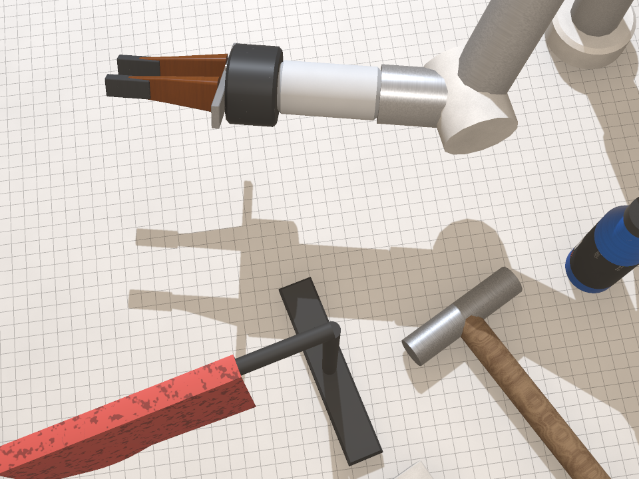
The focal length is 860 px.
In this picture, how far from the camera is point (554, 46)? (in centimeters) 81.3 cm.
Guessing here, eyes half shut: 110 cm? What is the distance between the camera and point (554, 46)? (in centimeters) 81.3 cm.
